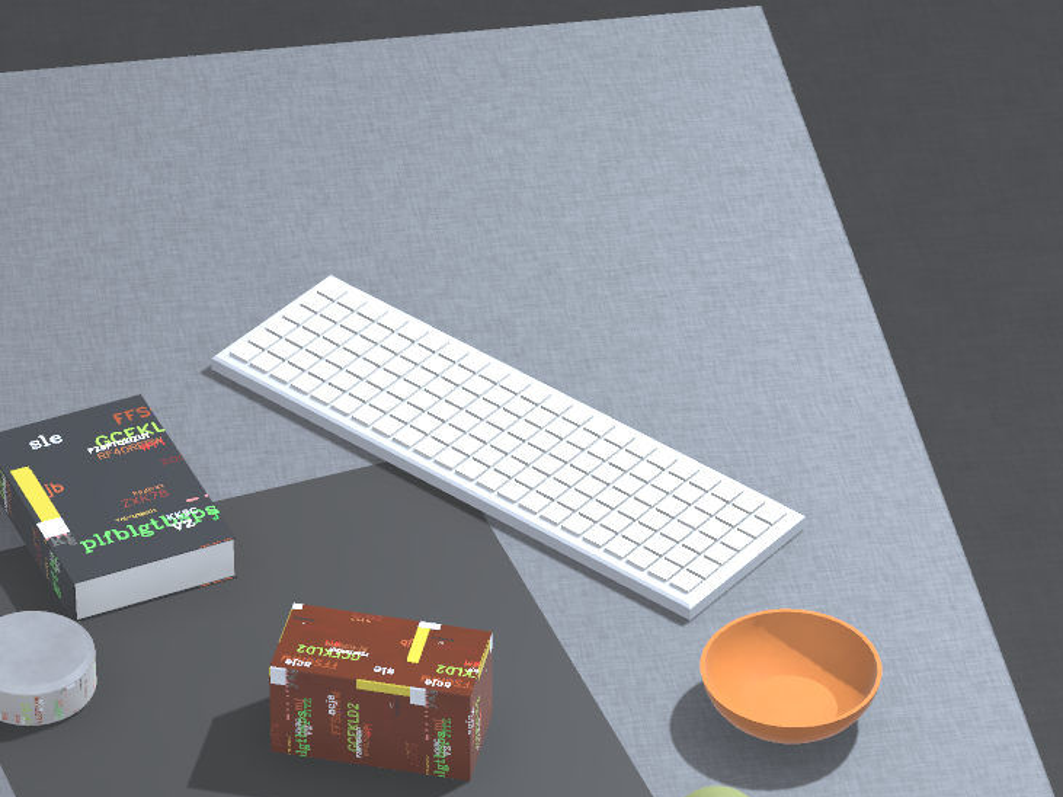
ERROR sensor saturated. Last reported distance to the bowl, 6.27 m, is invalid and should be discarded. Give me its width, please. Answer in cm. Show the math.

Depth ≈ 370.0 cm
Edges: (703, 677), (880, 677)
Size in pixels = 880 − 703 = 177 px
Focal length ≈ 5550 px
Actual size = depth × size in pixels / focal length = 370.0 × 177 / 5550 = 11.8 cm
